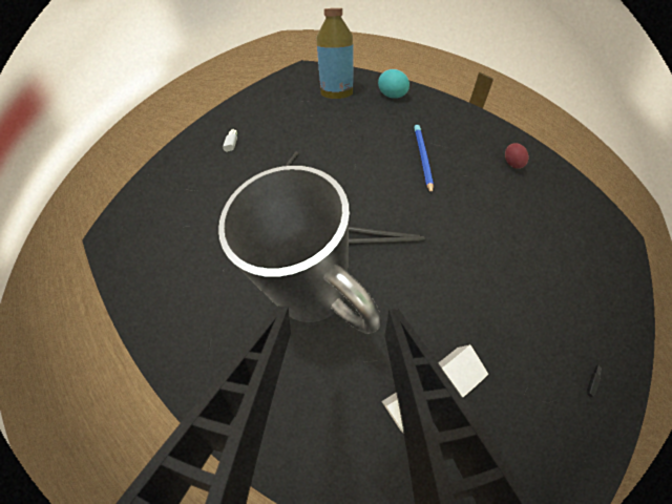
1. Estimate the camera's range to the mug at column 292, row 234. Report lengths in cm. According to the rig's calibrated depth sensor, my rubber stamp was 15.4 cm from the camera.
18.6 cm
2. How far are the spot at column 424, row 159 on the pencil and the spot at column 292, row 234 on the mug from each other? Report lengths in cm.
20 cm
